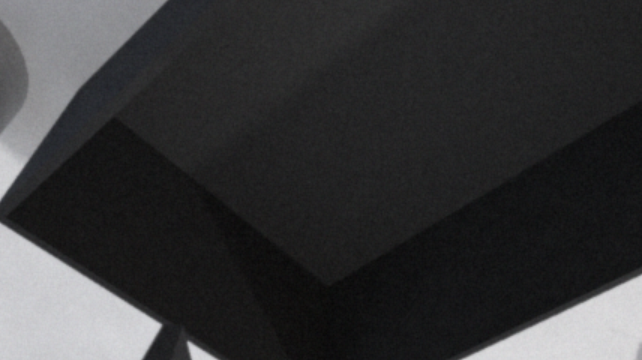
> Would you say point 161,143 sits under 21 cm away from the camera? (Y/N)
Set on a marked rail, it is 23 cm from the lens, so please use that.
N.
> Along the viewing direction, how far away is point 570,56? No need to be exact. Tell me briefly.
It's 20 cm away.
